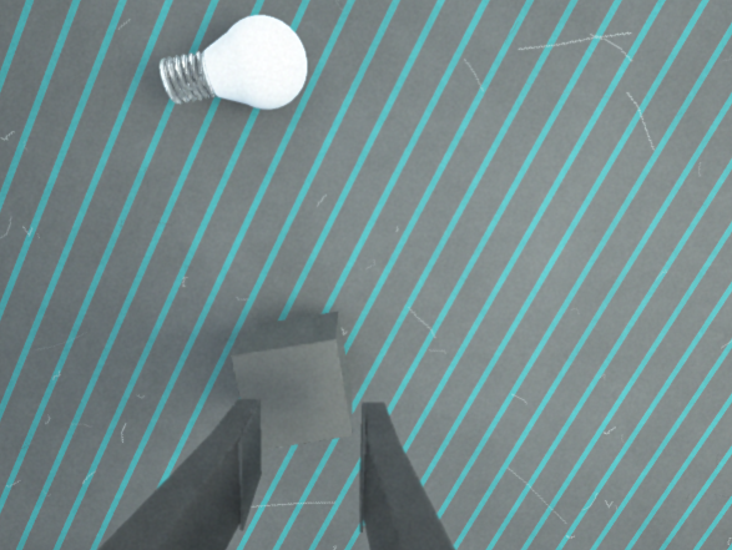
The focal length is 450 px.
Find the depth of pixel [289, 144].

Somewhere near 157 mm.

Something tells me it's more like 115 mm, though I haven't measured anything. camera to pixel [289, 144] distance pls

Its depth is about 157 mm.

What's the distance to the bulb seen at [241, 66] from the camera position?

Somewhere near 128 mm.

